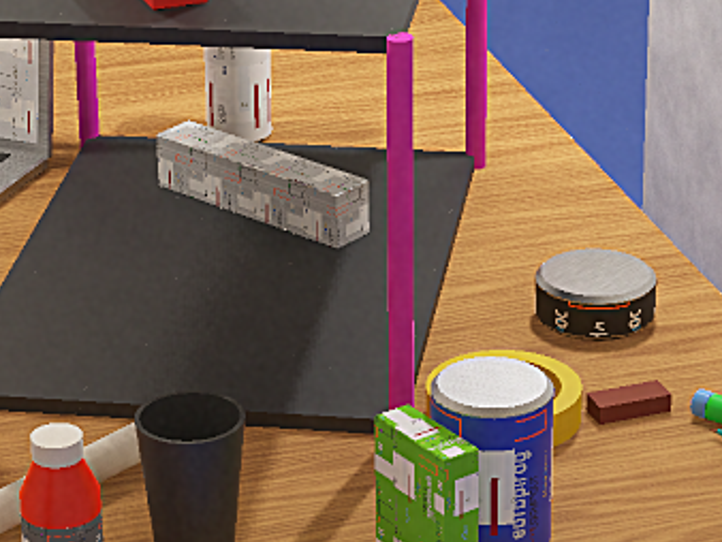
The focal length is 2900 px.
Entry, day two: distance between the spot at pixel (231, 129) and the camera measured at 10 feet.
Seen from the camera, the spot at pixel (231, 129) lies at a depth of 10 feet.
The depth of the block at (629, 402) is 8.2 feet.
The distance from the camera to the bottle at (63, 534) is 7.1 feet.
